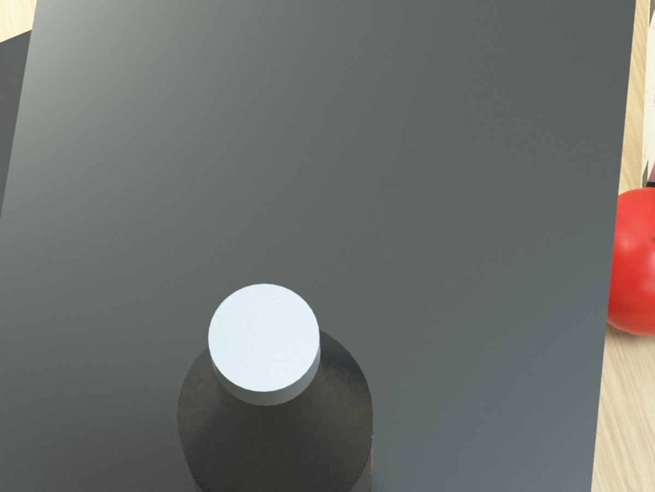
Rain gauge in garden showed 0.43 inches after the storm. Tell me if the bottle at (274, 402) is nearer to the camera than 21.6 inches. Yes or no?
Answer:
no
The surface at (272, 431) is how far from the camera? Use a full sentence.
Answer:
The depth of the surface at (272, 431) is 28.3 inches.
